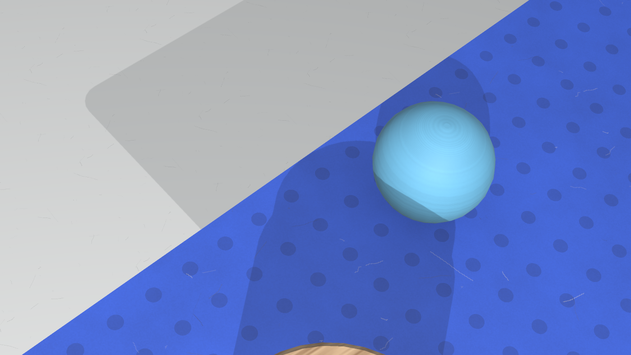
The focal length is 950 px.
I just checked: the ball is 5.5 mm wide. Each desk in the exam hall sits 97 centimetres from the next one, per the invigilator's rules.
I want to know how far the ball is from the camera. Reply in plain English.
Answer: Roughly 41.5 centimetres.
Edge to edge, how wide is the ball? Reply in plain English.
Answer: Roughly 5.5 centimetres. The 5.5 mm figure must have the wrong number or unit.
